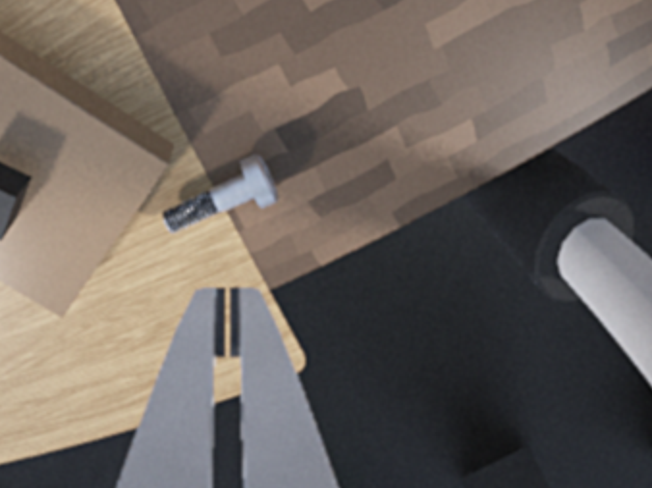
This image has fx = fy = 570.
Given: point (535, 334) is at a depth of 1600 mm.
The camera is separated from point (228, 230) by 345 mm.
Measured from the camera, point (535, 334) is 1600 mm away.
